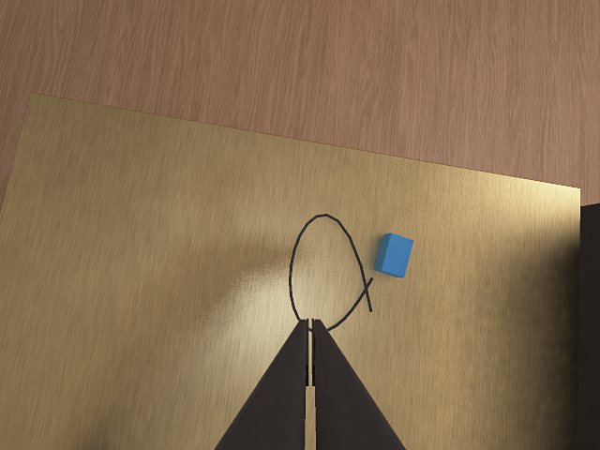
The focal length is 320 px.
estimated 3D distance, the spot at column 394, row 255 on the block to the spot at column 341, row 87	48 in
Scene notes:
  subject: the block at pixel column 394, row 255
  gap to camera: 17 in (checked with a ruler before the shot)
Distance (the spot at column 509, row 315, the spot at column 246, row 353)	15 in
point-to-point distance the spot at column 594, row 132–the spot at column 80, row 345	88 in
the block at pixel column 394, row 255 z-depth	17 in
